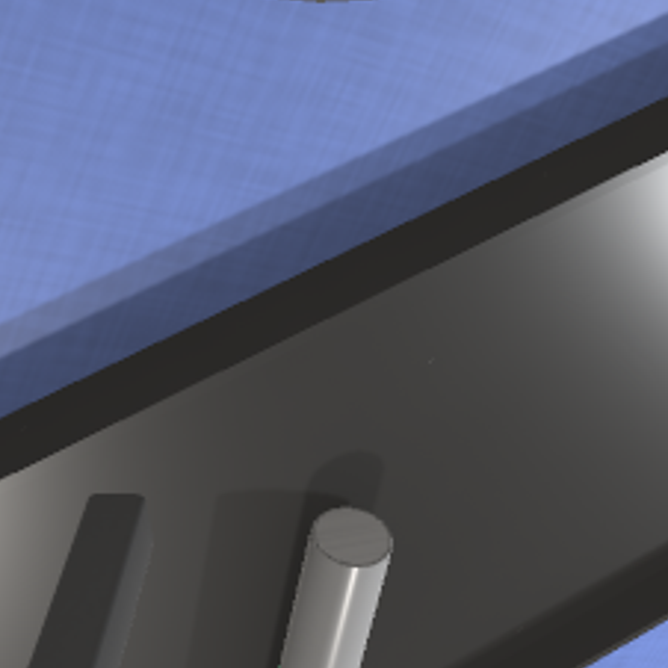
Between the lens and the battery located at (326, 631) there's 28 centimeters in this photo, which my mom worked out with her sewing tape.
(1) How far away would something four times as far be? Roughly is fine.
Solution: 112 centimeters
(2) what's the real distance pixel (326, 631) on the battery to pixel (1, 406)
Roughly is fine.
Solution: roughly 9 centimeters
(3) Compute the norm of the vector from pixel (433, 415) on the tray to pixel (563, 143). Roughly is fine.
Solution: roughly 7 centimeters
